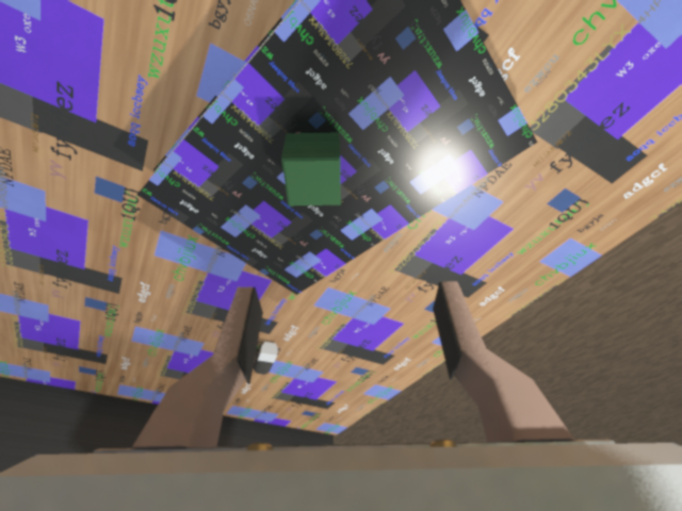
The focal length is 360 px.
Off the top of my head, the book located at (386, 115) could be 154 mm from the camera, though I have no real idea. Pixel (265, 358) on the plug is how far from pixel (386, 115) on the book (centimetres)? From pixel (386, 115) on the book to pixel (265, 358) on the plug it is 30.1 cm.
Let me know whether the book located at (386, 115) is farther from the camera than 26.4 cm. No.
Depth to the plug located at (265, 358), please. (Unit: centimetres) The camera depth at the plug located at (265, 358) is 39.9 cm.
